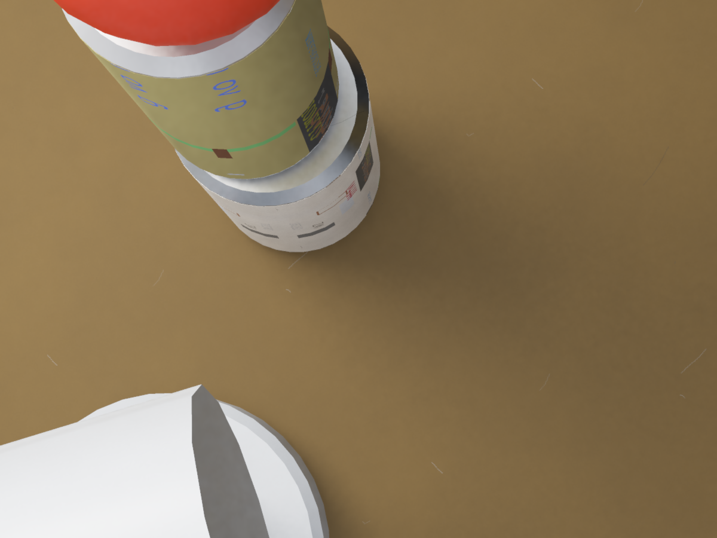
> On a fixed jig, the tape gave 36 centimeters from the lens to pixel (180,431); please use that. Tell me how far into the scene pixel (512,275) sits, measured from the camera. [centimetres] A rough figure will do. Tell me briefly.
57 centimeters.
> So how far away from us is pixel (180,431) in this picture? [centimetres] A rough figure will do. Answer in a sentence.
That's 36 centimeters.
